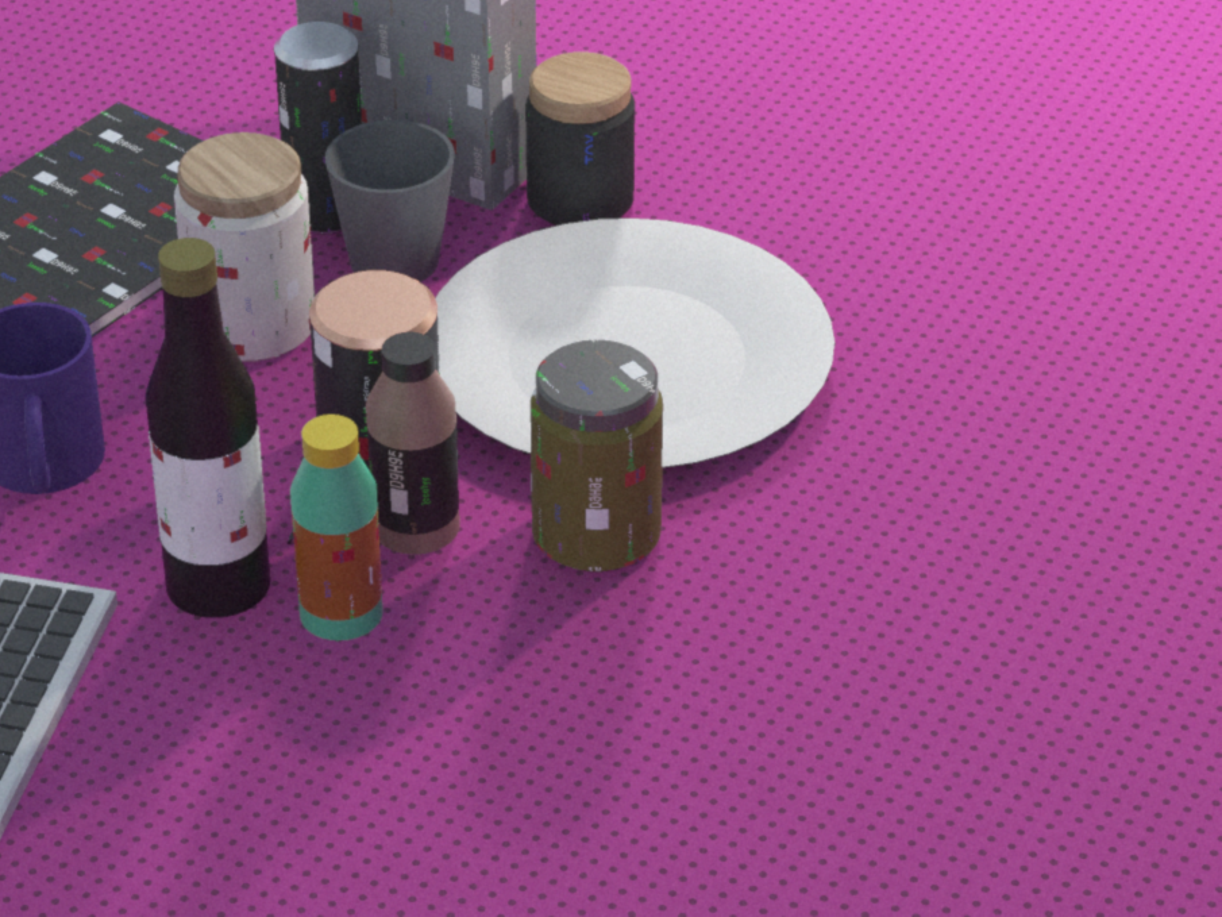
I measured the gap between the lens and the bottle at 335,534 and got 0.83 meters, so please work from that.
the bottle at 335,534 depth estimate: 0.83 meters
